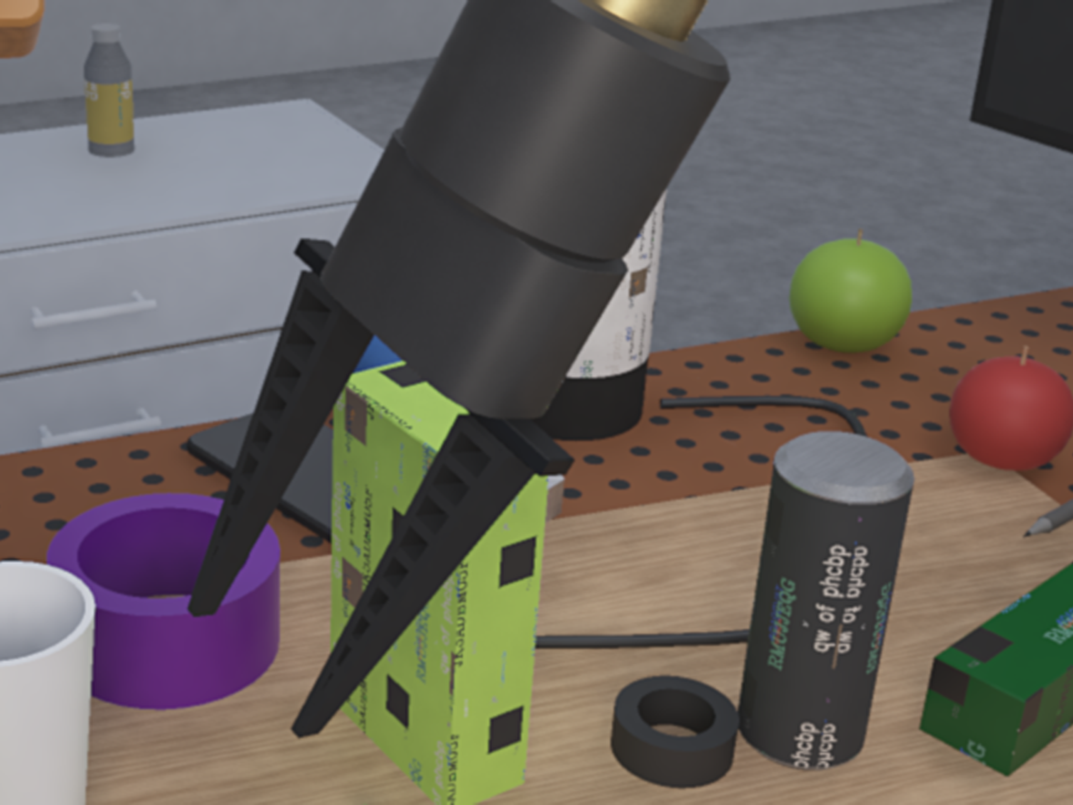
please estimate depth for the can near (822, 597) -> 26.1 in.
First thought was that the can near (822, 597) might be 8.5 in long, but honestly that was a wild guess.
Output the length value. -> 5.5 in.
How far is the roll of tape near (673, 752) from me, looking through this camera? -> 26.9 in.
